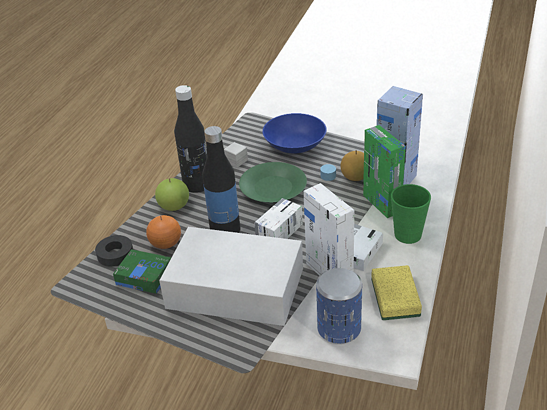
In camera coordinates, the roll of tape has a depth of 1.43 m.
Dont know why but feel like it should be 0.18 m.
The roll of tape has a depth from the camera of 1.43 m.
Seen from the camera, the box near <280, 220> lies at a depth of 1.42 m.
